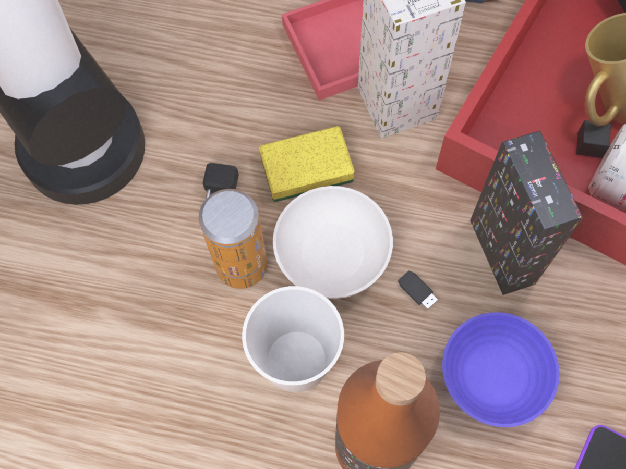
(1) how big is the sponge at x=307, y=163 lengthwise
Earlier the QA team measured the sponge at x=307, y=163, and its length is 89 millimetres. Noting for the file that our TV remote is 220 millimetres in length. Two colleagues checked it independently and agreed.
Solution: 89 millimetres
